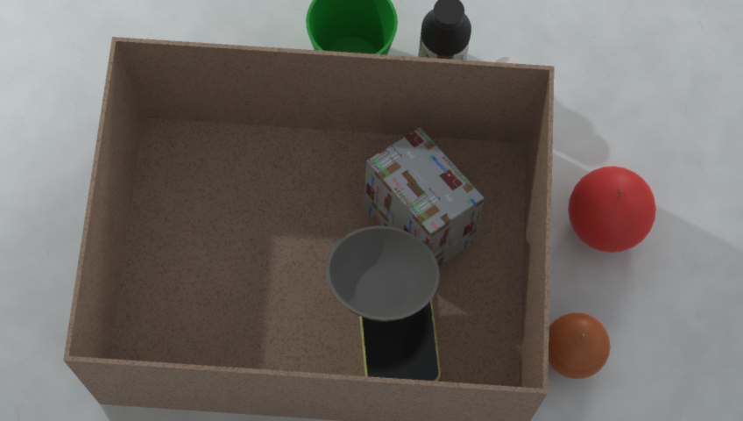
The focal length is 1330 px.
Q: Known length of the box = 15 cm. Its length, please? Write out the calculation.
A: Real span = 15.0 cm (your figure)
There's nothing to calculate: the length is 15.0 cm.
